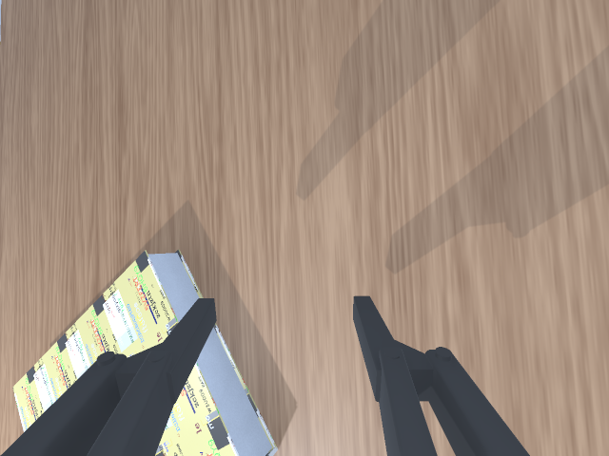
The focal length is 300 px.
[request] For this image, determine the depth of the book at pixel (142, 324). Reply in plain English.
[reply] It's about 17.8cm away.
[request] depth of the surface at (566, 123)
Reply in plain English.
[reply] Estimated at 11.4cm.
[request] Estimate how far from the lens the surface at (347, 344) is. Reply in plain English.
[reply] It's about 14.9cm away.
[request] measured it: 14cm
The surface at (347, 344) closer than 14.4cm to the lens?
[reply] Yes
